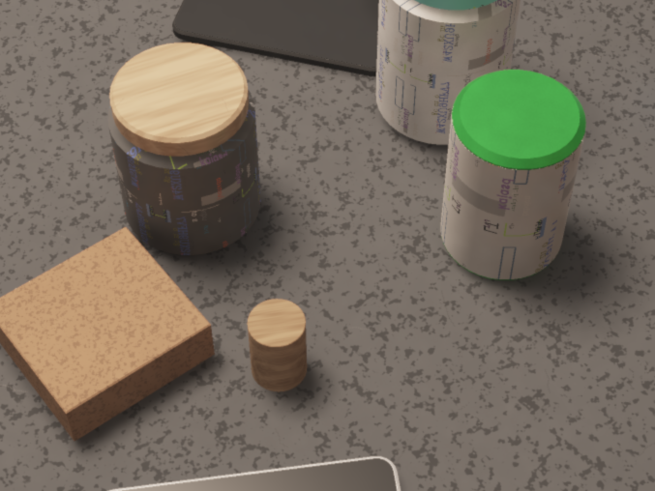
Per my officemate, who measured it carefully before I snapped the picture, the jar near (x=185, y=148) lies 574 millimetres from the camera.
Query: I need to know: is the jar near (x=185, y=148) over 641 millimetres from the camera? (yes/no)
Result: No
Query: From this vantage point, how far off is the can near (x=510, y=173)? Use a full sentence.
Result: In camera coordinates, the can near (x=510, y=173) has a depth of 562 millimetres.
